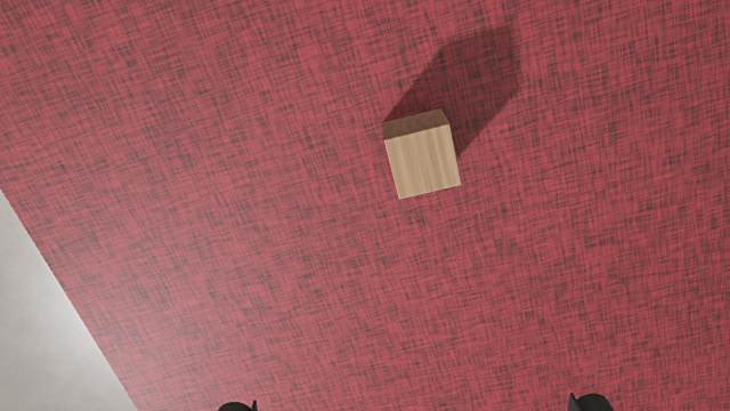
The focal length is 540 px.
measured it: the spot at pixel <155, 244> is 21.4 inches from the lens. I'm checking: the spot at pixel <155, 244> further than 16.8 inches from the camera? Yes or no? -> Yes.
